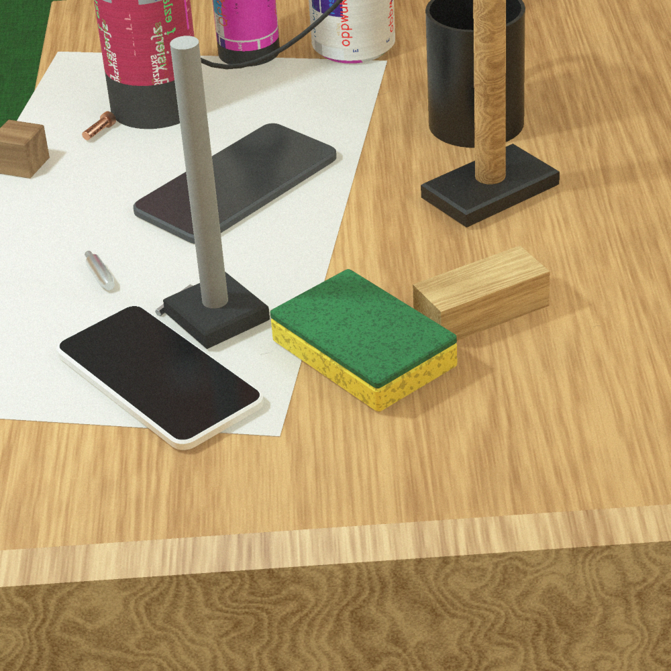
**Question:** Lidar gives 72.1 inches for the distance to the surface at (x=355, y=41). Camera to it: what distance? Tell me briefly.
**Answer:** According to the information above, 72.1 inches.

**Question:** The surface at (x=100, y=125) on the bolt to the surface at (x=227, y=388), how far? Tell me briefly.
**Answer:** It comes to 17.9 inches.

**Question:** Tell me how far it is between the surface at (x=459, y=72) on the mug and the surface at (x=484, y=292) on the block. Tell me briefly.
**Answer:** It comes to 11.6 inches.

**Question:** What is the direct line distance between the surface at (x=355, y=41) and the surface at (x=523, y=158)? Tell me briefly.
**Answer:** Straight line: 10.8 inches.

